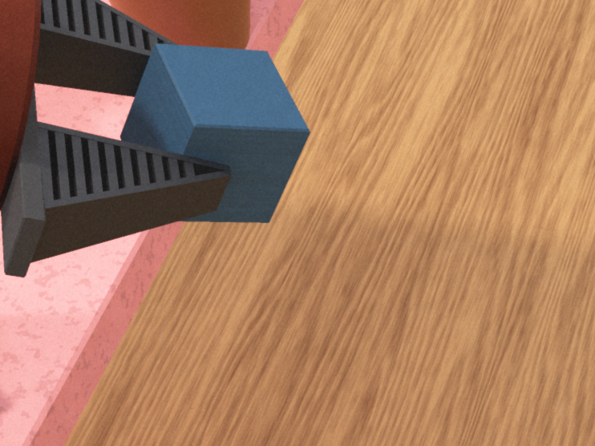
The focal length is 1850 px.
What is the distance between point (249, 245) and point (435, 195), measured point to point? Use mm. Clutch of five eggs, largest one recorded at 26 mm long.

It comes to 194 mm.

